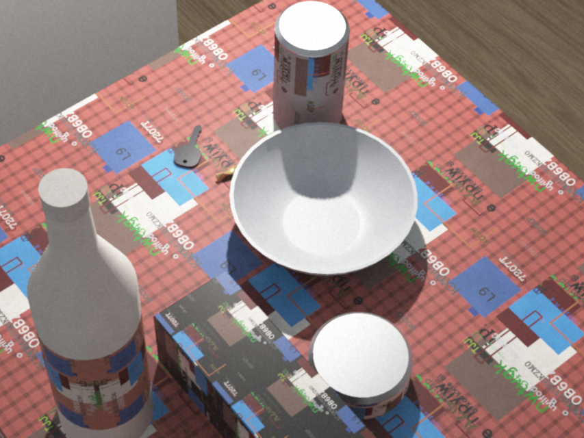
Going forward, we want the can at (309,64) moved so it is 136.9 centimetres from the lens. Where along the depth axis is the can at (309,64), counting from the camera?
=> 112.1 centimetres
